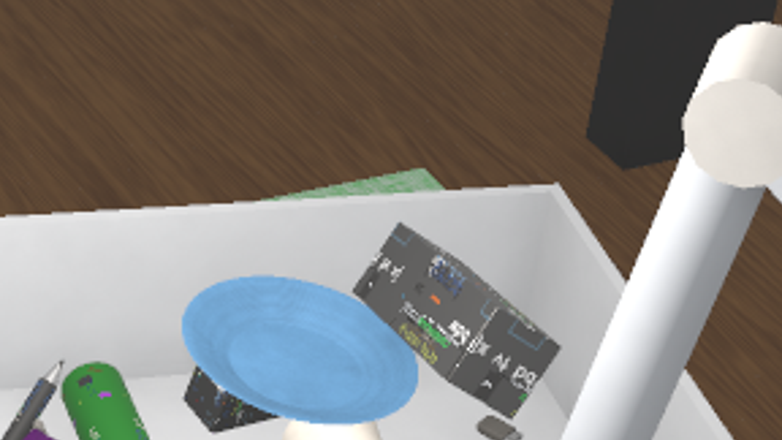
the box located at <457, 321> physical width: 0.08 metres.
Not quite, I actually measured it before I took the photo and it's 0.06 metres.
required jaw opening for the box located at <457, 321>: 0.06 metres.
